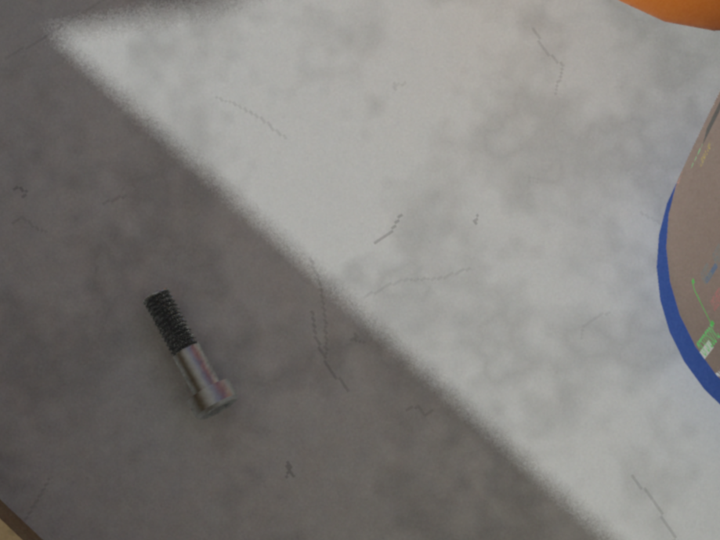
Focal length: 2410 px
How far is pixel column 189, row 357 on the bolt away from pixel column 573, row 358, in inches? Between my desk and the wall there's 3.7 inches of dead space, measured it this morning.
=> about 2.5 inches
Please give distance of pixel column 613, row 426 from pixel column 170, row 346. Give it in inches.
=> about 2.9 inches
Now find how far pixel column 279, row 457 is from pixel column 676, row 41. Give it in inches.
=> about 3.8 inches
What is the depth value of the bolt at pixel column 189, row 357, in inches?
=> about 15.4 inches
